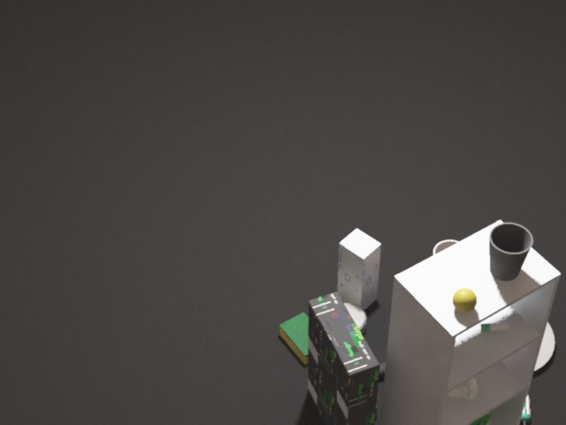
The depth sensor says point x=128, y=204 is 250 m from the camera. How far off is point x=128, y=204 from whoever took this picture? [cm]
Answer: I think there's been a mix-up: it looks like 252 cm, not 250 m.
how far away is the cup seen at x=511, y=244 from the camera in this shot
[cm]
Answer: 169 cm
